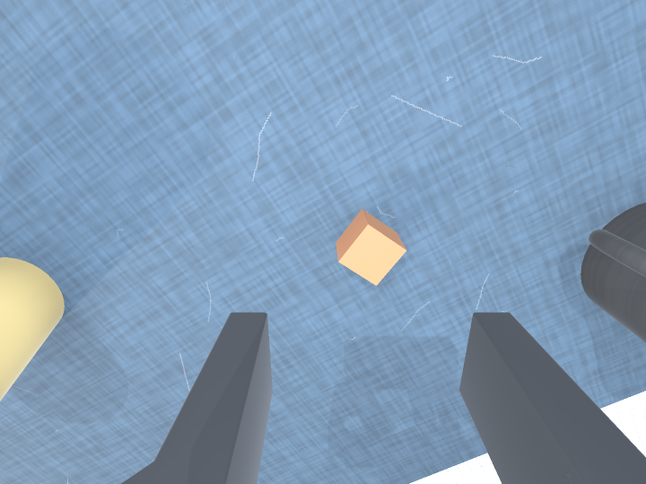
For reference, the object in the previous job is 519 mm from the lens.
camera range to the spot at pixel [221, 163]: 204 mm
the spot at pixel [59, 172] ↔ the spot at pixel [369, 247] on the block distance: 175 mm
